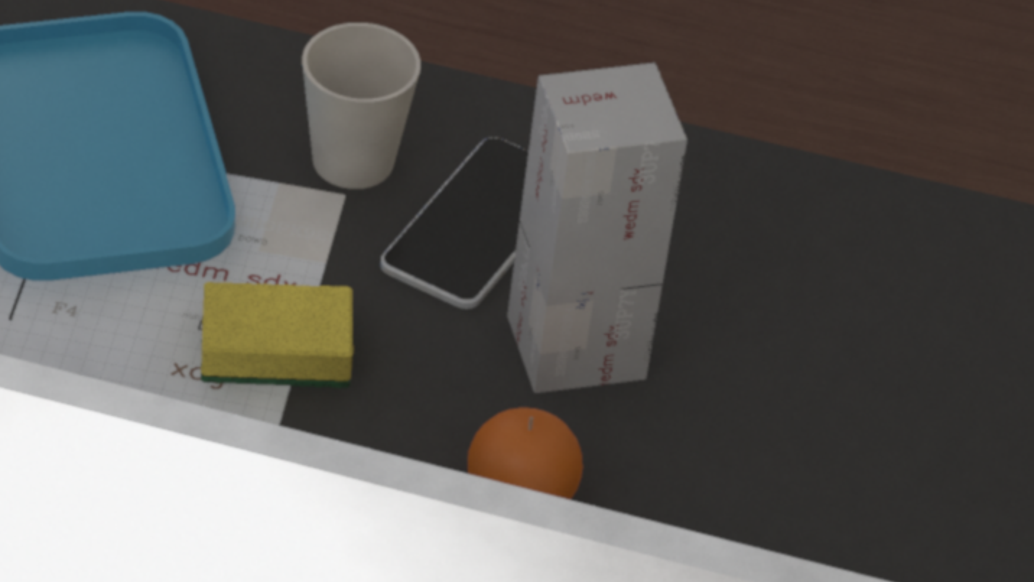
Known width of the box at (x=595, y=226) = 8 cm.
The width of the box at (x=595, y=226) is 8 cm.
